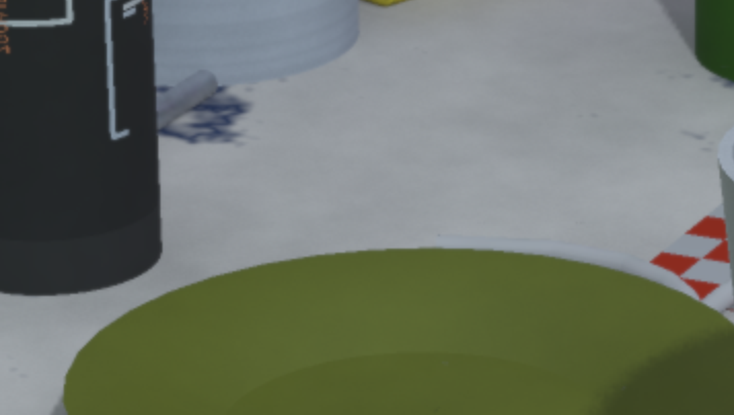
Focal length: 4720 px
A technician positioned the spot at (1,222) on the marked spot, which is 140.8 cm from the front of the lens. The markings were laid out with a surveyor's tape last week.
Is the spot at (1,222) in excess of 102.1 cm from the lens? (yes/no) yes
